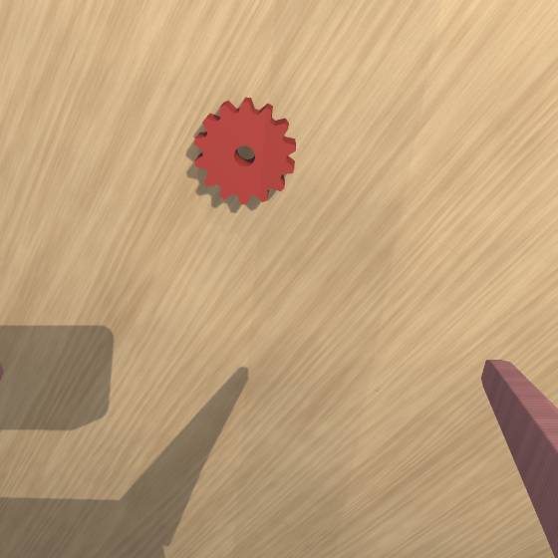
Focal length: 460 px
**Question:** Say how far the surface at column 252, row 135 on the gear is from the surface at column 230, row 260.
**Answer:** around 67 mm

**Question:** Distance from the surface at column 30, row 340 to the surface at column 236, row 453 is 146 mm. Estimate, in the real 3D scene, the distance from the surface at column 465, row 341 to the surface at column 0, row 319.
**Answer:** around 257 mm

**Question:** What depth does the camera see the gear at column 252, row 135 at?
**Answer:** around 188 mm

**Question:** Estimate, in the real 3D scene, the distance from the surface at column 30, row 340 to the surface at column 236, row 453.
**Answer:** 146 mm

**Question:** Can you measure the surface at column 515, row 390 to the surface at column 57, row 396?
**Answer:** around 272 mm

